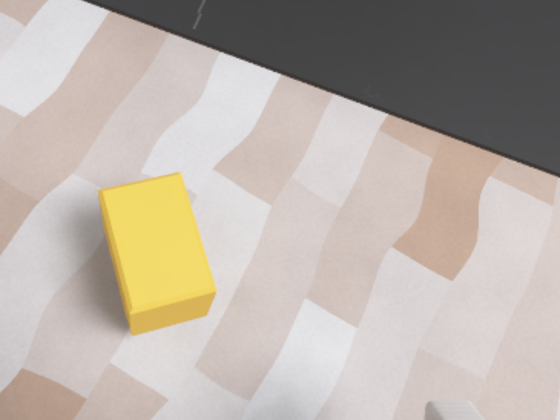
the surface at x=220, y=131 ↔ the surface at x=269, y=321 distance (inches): 2
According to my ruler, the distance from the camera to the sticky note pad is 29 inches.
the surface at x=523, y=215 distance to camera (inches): 8
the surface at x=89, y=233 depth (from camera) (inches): 7
